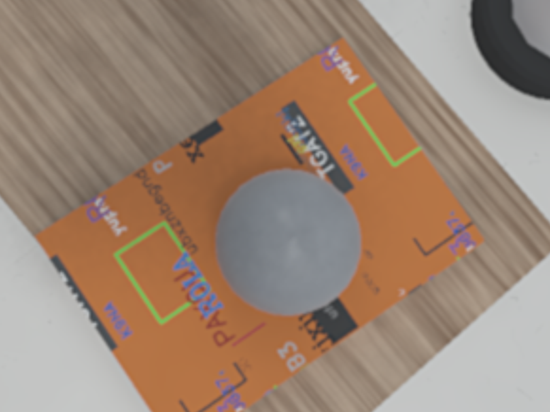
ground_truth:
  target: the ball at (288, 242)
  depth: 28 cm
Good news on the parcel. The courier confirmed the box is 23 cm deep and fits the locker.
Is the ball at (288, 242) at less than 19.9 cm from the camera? nope
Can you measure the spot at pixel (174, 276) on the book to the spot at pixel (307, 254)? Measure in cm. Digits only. 6.3
